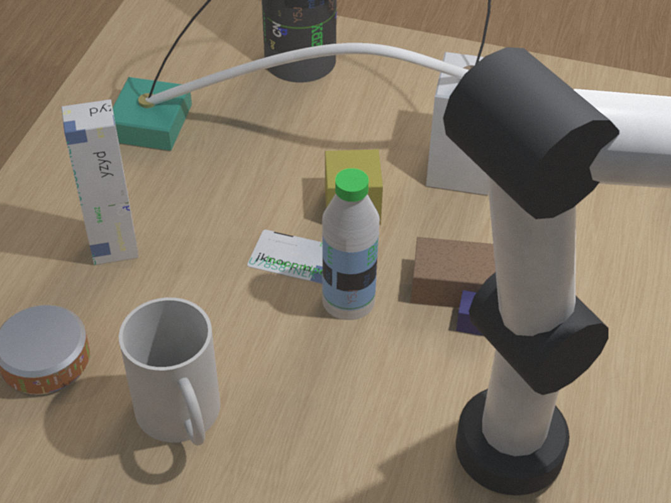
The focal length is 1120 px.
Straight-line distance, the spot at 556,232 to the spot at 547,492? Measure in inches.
13.1

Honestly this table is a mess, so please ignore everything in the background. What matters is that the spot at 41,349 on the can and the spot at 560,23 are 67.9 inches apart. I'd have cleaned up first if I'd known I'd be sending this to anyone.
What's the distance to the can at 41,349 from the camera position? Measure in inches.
37.9

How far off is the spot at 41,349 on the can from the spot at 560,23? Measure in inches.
67.9

